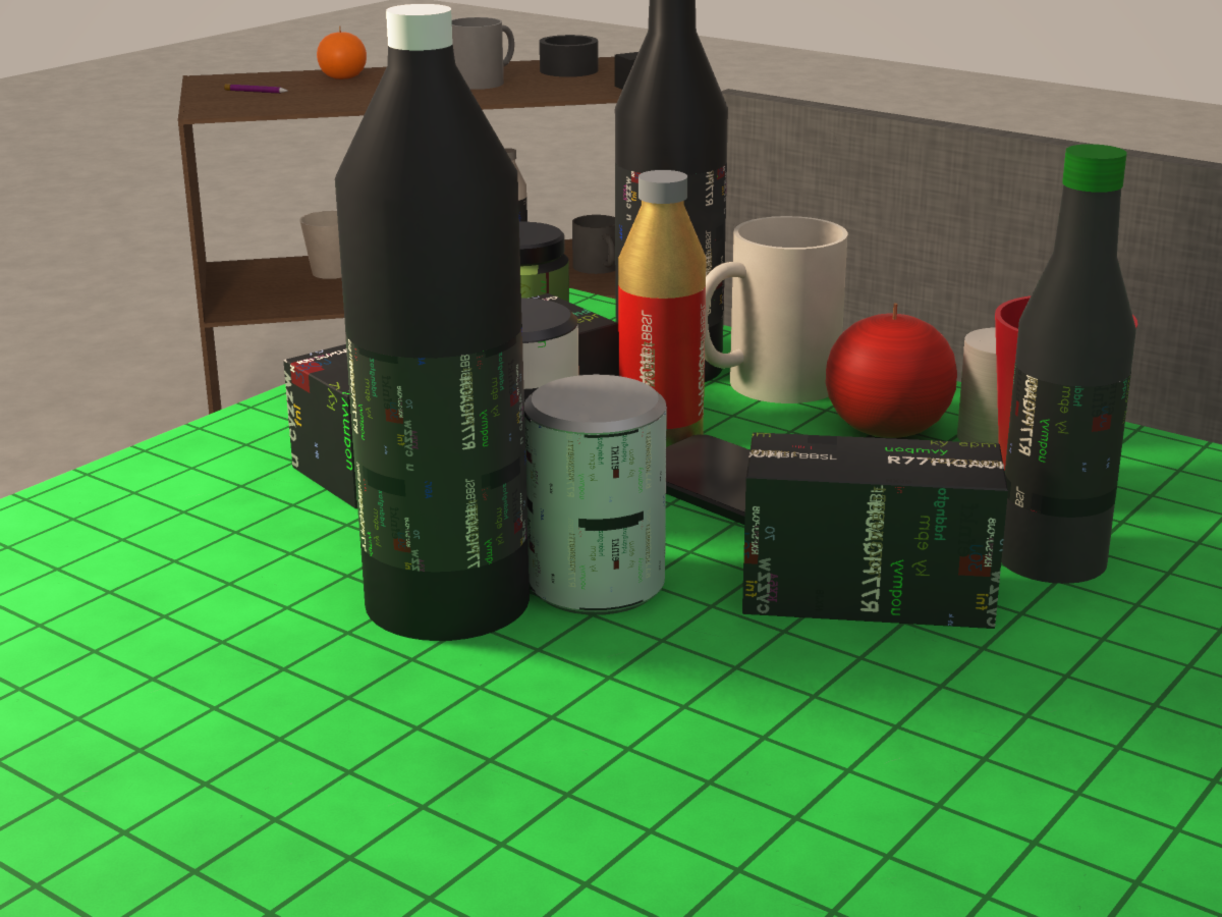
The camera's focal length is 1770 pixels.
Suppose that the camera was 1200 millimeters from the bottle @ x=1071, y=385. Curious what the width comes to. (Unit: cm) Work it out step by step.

Distance ≈ 120.0 cm (from the question)
Edge pixels: (1017, 356), (1131, 370)
Apparent size = √((1131 − 1017)² + (370 − 356)²) = 115 px
Real size = distance × apparent size / focal length = 120.0 × 115 / 1770 = 7.8 cm
